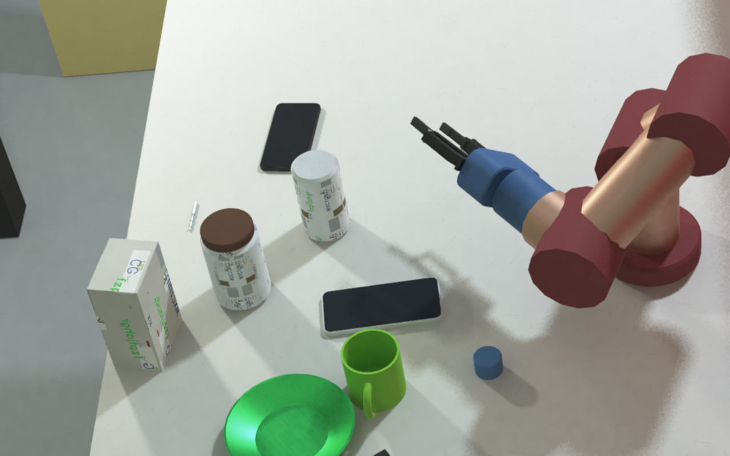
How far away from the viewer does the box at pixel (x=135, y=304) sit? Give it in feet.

7.4

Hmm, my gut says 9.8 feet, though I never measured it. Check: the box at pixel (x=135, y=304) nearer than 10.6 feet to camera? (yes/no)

yes

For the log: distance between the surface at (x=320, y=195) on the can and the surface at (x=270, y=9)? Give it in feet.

1.8

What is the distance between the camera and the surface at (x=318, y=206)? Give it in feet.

7.9

